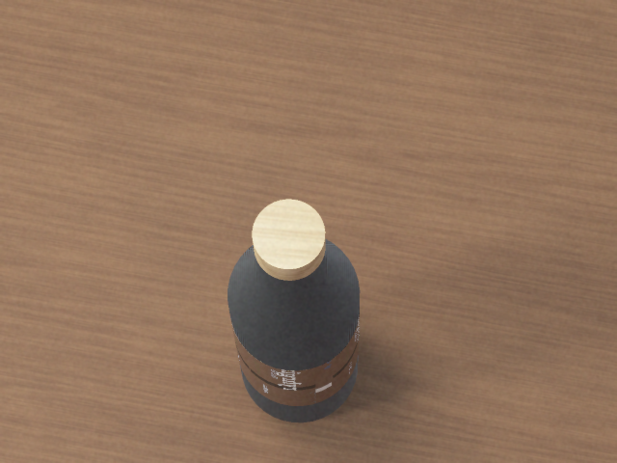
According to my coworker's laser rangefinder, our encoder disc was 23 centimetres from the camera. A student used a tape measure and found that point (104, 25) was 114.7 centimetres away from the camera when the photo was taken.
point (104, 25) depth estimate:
114.7 centimetres.
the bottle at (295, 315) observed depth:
92.2 centimetres.
